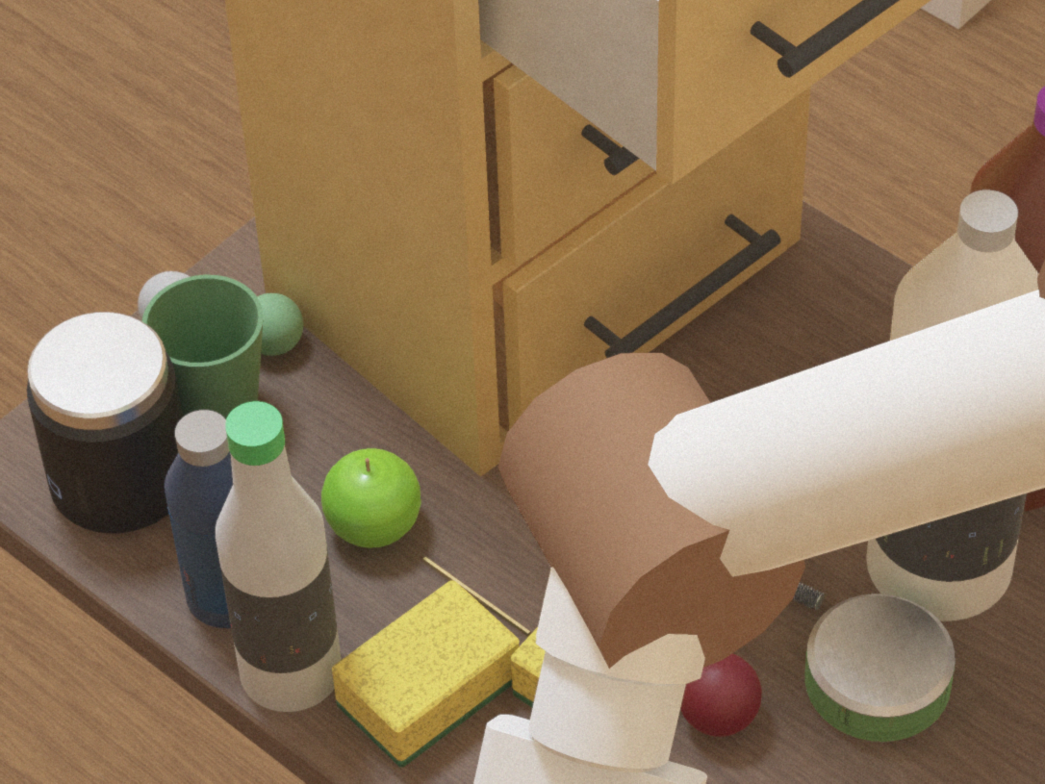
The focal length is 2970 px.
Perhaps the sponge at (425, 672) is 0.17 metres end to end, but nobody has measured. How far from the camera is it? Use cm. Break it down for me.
Physical span: about 10.0 cm
Edges: (357, 725), (496, 619)
Span in the image = sqrt((496 - 357)^2 + (725 - 619)^2) = 175 px
Depth = focal length * physical span / span in the image = 2970 * 10.0 / 175 = 169.7 cm
